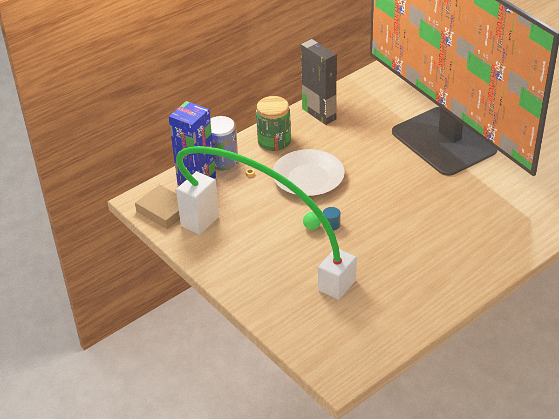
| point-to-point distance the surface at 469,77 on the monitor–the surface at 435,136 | 0.23 metres |
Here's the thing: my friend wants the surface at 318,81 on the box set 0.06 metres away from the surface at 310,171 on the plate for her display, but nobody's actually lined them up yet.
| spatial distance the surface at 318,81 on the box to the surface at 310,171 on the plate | 0.23 metres |
